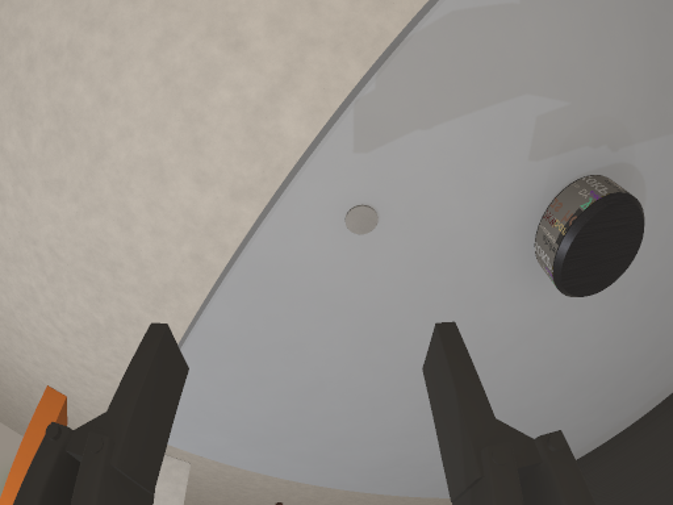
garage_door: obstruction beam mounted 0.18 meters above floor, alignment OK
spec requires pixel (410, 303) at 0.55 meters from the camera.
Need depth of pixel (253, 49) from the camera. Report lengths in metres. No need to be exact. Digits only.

0.65

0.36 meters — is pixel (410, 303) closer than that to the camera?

yes

